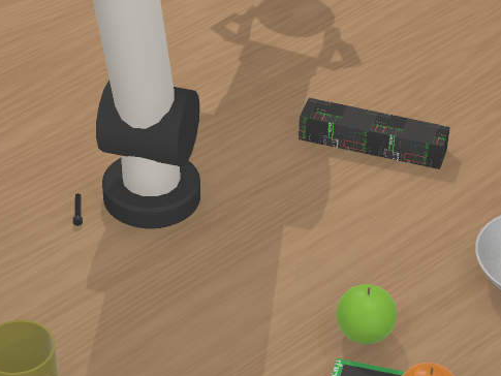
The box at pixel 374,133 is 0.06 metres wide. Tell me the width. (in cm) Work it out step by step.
True size = 6.0 cm (as stated)
So the width is 6.0 cm.
